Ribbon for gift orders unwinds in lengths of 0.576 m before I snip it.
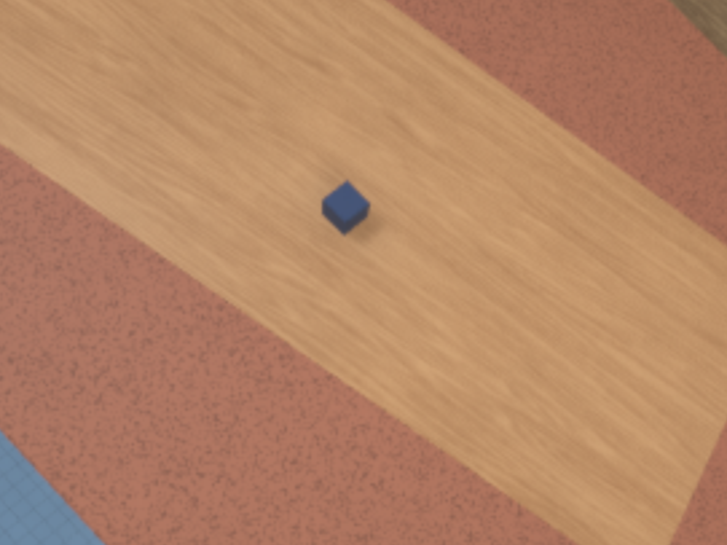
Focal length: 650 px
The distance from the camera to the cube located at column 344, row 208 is 0.438 m.
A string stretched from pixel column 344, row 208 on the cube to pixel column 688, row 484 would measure 0.299 m.
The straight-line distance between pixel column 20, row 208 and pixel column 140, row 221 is 0.068 m.
